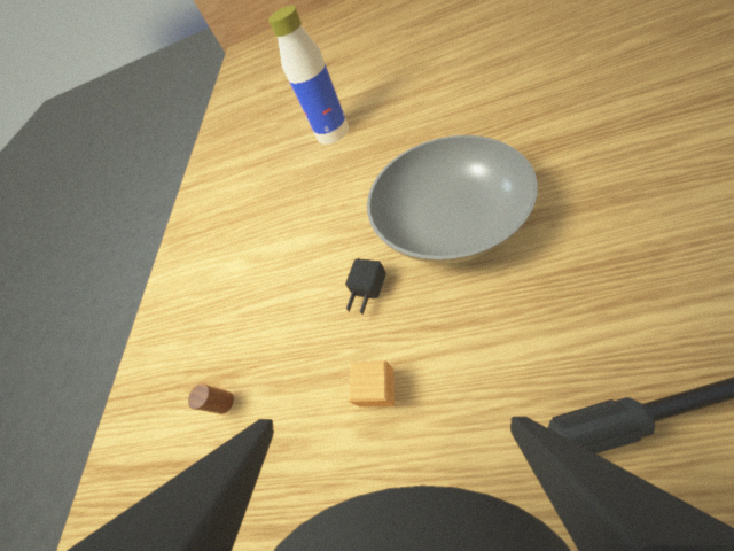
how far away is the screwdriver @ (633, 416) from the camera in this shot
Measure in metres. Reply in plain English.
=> The range from the camera to the screwdriver @ (633, 416) is 0.164 metres.
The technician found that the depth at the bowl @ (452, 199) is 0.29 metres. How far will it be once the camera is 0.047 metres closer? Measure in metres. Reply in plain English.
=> That comes to 0.243 metres.
